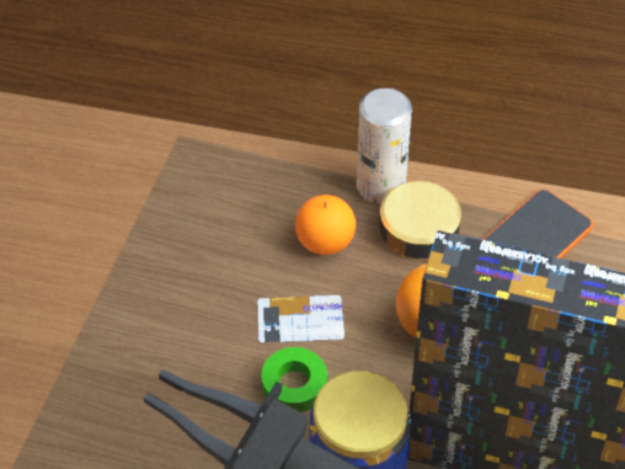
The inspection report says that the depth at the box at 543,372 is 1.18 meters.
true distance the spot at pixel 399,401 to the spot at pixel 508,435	0.11 meters
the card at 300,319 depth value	1.46 meters
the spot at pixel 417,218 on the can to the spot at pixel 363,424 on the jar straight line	0.33 meters
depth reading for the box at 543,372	1.18 meters
